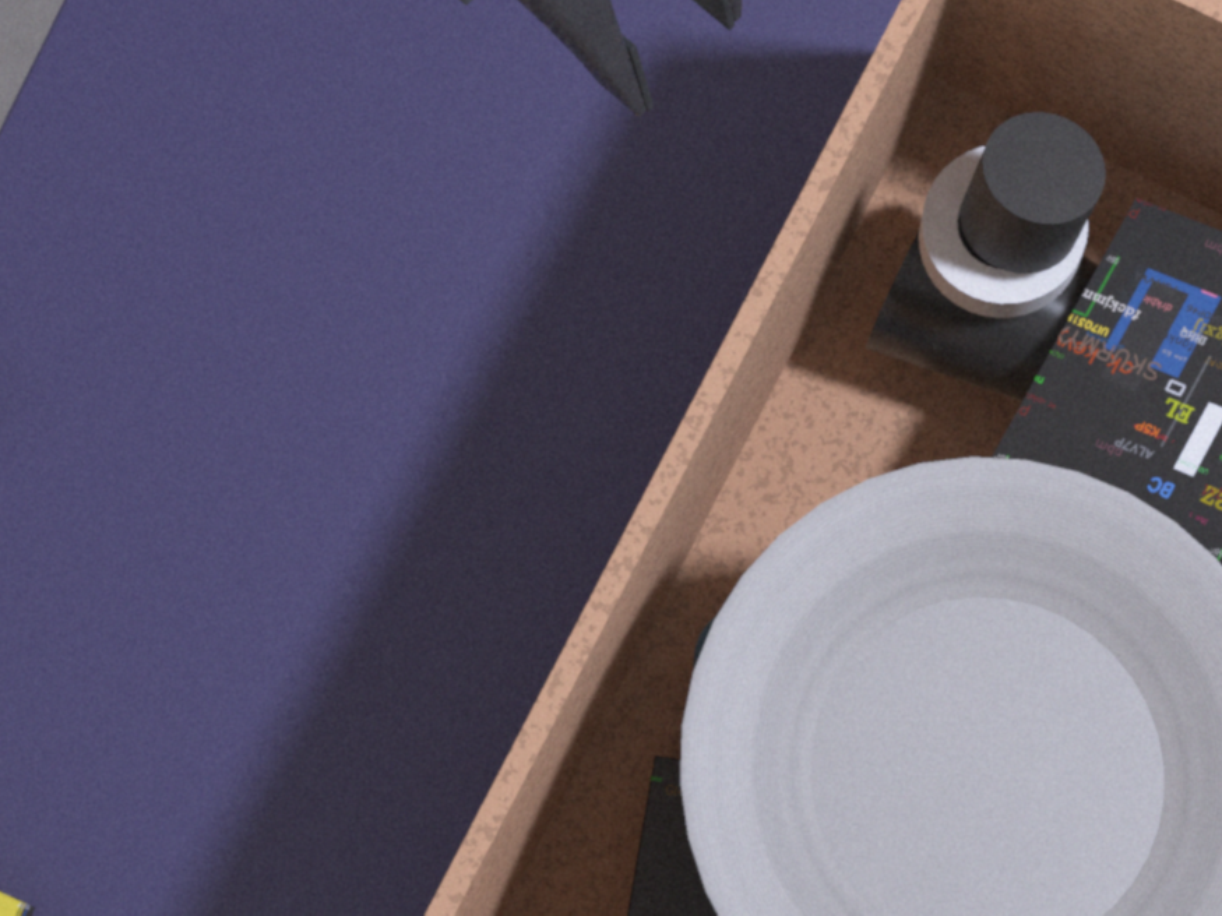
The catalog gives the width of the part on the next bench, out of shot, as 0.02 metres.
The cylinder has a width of 0.039 metres.
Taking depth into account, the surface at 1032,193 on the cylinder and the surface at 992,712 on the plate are 0.166 metres apart.
